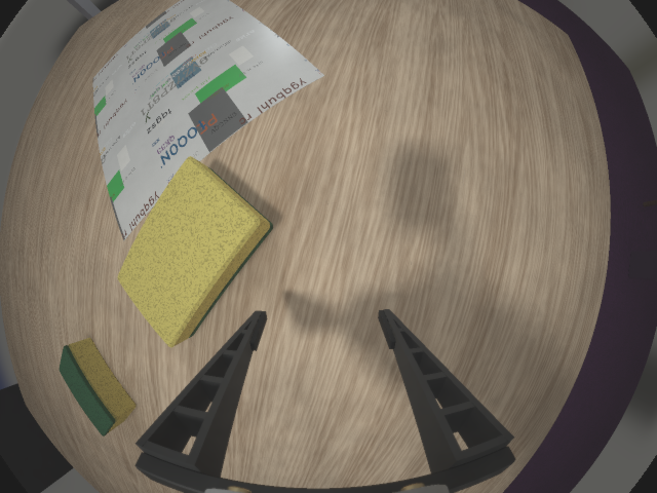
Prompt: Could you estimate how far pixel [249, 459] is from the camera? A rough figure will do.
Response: roughly 15 centimetres

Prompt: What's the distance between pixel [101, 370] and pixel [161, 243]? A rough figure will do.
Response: roughly 18 centimetres

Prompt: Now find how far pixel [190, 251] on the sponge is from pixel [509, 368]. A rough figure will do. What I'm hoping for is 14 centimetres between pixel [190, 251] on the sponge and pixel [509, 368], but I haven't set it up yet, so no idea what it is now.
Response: roughly 24 centimetres

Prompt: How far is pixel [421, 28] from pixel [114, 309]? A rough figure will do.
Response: roughly 38 centimetres

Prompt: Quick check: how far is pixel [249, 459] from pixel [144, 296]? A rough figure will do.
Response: roughly 16 centimetres

